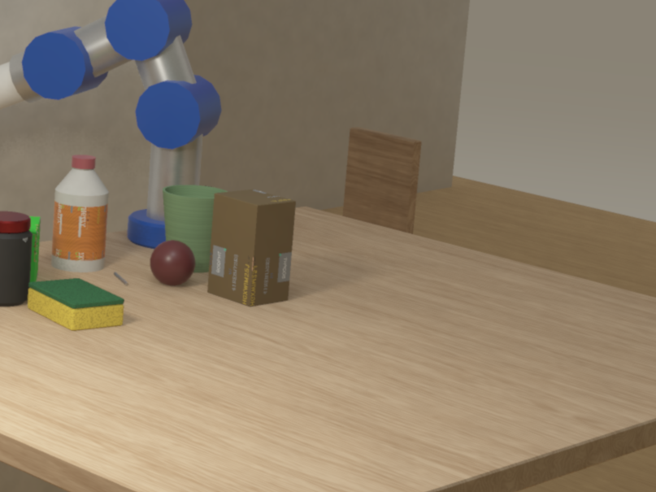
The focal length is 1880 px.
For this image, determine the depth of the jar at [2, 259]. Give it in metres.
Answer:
Roughly 2.15 m
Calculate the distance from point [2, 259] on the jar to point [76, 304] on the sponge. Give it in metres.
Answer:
Roughly 0.12 m
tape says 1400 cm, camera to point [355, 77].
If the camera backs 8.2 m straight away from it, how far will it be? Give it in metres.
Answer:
22.2 m
